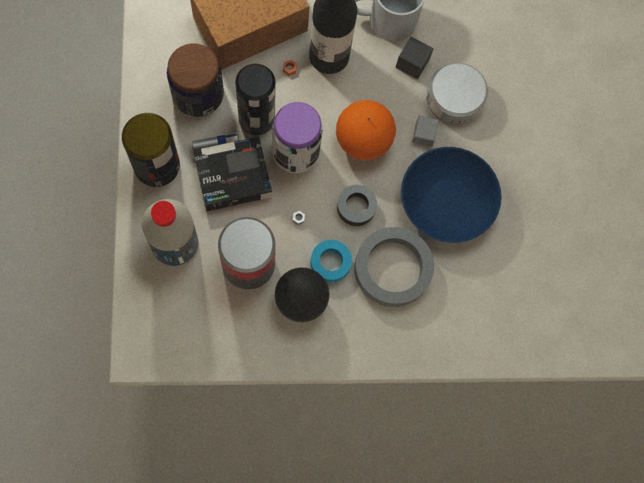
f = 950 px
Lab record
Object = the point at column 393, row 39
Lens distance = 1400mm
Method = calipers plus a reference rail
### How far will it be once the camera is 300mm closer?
1100mm.

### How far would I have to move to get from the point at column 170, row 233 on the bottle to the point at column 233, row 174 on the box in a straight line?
~171mm.

